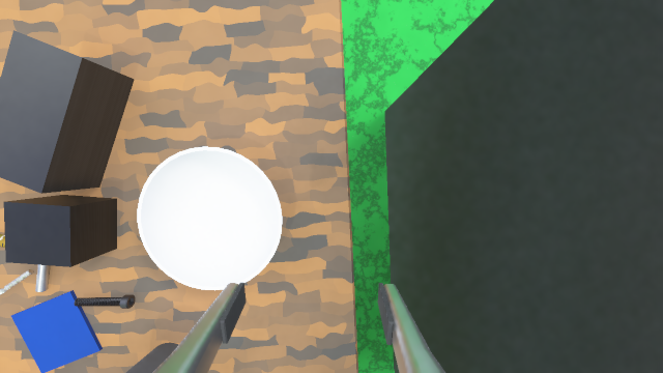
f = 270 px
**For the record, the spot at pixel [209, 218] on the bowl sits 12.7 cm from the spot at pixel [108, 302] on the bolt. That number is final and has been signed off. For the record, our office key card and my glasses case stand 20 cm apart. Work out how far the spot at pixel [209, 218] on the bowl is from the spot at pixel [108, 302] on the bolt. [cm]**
12.7 cm

